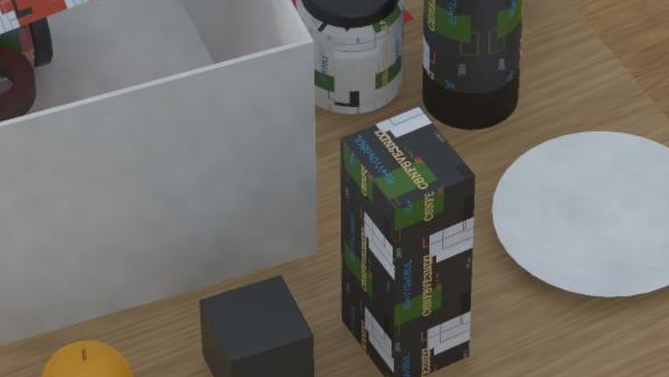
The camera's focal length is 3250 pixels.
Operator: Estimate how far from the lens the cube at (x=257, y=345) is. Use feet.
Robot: 7.5 feet
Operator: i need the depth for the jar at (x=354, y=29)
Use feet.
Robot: 8.1 feet
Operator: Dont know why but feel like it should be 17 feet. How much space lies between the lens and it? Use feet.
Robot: 8.1 feet
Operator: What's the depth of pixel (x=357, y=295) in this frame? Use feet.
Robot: 7.7 feet
